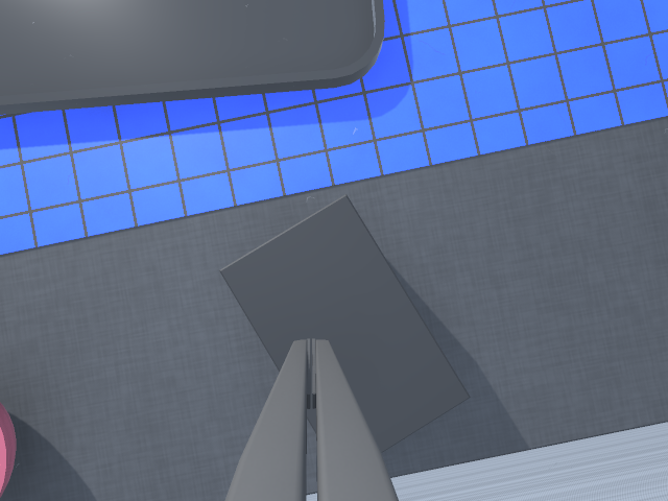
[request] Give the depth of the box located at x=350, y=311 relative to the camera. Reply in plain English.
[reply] Close to 0.156 meters.
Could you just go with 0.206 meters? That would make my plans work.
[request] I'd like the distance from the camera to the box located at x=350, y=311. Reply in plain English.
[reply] It's about 0.156 meters away.
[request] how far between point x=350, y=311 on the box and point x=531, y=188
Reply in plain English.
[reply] About 0.133 meters, straight-line.
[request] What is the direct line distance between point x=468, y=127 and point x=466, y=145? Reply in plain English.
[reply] roughly 0.011 meters
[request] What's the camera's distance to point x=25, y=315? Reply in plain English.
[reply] Roughly 0.198 meters from the viewpoint.
